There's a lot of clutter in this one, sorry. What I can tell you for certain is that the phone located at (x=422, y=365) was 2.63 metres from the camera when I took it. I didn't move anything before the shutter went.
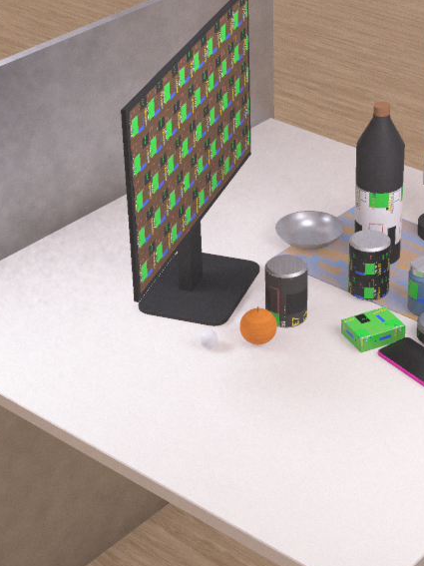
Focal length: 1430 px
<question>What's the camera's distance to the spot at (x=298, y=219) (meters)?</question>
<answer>Approx. 3.08 metres.</answer>
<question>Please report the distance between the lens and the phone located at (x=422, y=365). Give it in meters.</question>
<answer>2.63 metres.</answer>
